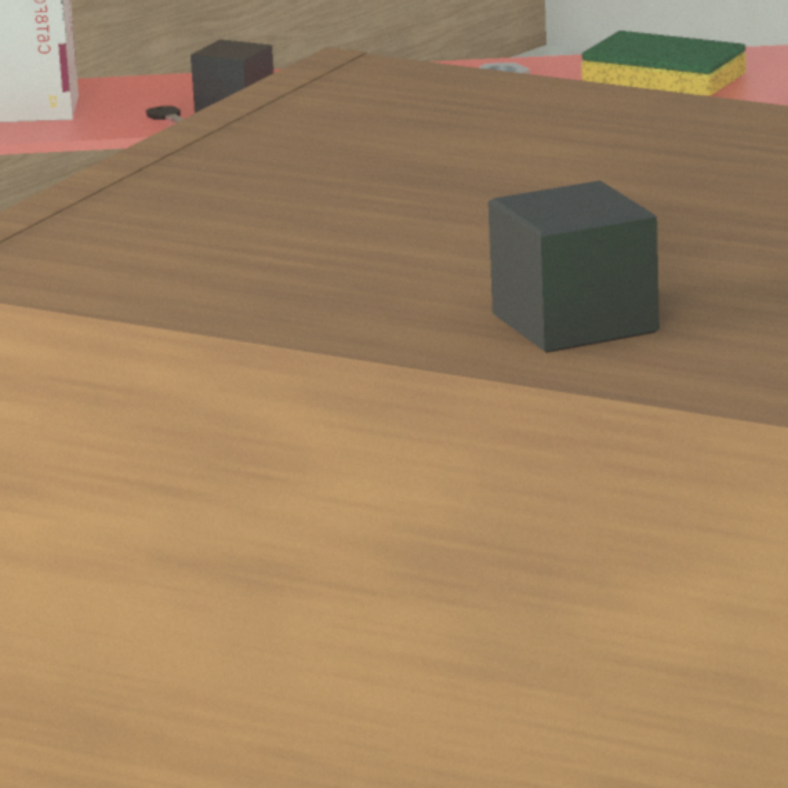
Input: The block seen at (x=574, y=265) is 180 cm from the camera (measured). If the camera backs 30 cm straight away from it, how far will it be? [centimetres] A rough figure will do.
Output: 210 cm.
